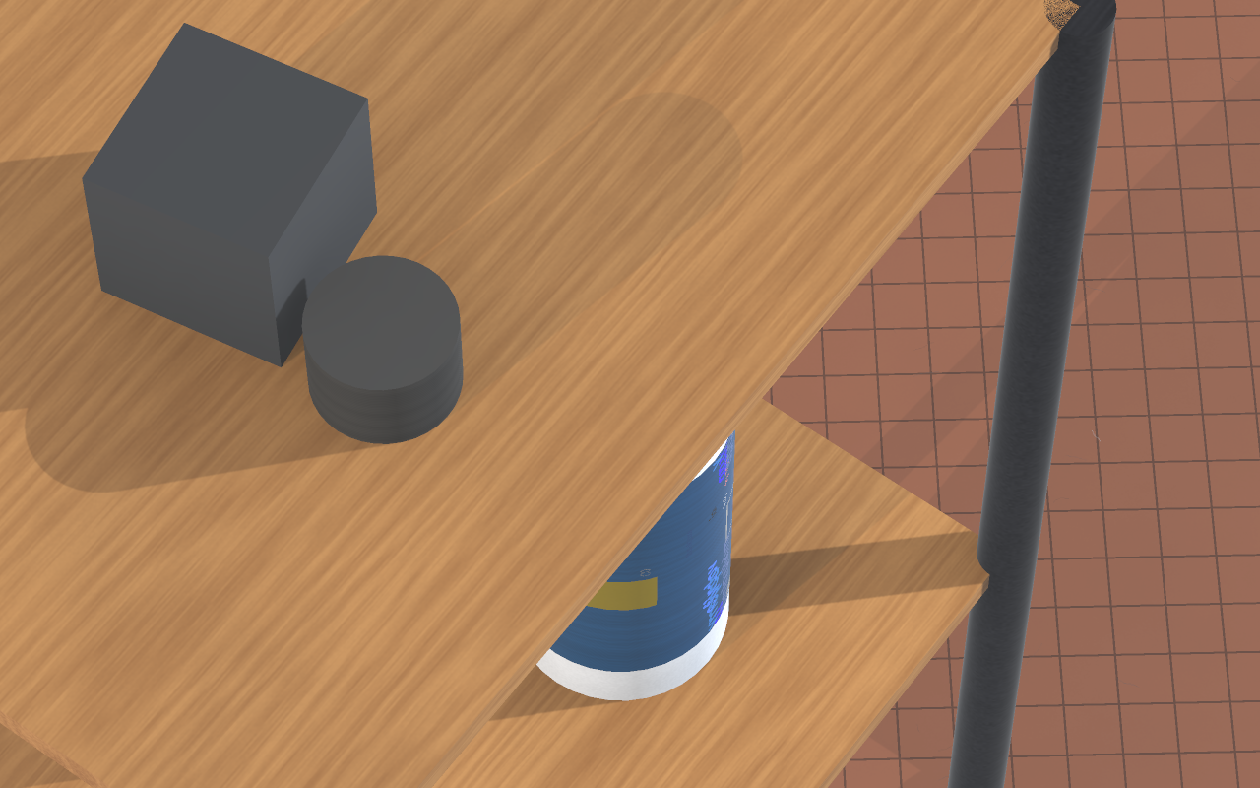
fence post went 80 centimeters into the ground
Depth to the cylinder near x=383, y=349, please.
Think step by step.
Actual span ≈ 2.9 cm
Endpoints: (305, 354), (461, 345)
Apparent span = √((461 - 305)² + (354 - 345)²) = 156 px
Focal length ≈ 4940 px
Depth = focal length × actual span / apparent span = 4940 × 2.9 / 156 = 91.8 cm
